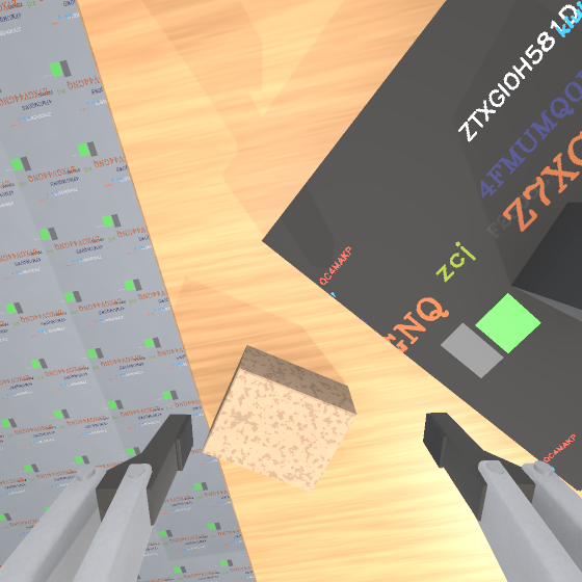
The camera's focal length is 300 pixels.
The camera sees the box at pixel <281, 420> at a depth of 164 mm.
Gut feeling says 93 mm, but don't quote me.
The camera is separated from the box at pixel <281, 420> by 164 mm.
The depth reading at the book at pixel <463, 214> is 145 mm.
